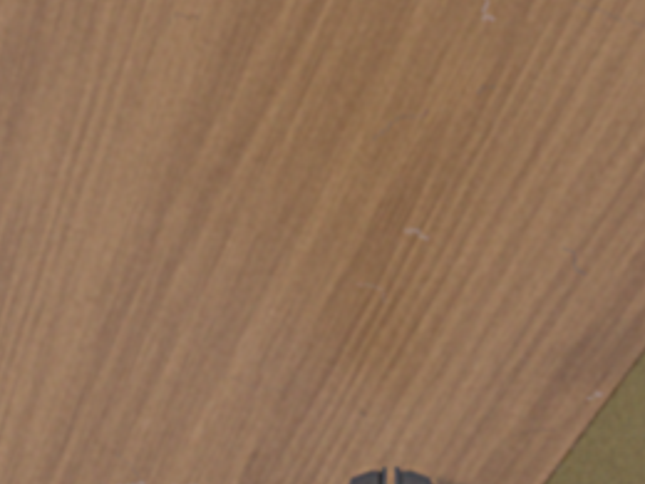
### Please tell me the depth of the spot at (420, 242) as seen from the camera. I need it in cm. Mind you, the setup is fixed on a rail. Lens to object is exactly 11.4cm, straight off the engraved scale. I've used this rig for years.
11.4

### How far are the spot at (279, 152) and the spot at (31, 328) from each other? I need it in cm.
4.1

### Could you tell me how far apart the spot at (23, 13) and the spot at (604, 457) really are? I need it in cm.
95.3

